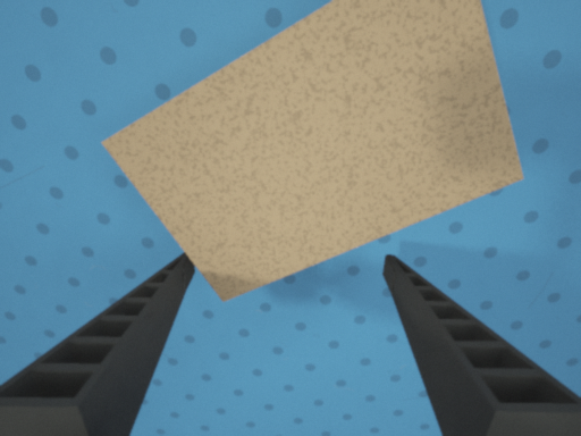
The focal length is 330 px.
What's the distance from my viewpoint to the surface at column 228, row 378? 24 cm.
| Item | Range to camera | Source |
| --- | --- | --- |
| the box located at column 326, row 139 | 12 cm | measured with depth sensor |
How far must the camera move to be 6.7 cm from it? 5.3 cm.
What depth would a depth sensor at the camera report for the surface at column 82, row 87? 16 cm.
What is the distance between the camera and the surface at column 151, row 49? 15.1 cm.
